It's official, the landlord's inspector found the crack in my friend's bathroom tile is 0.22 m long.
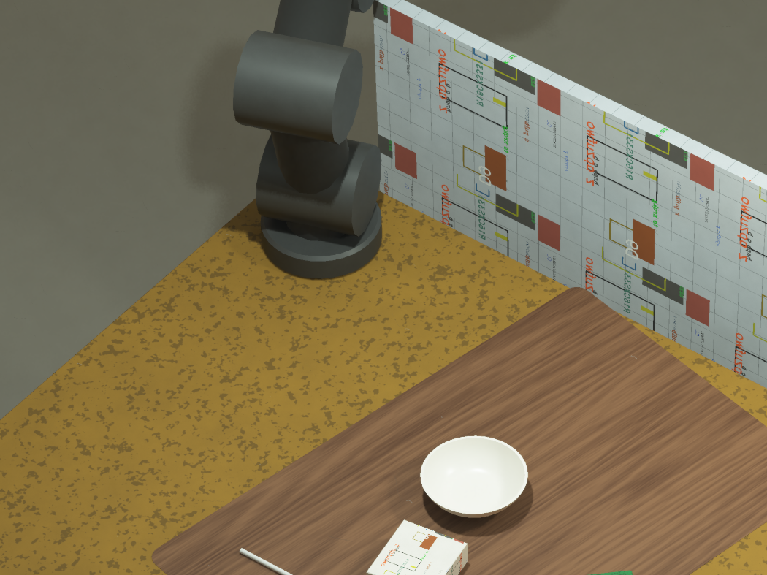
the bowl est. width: 0.11 m
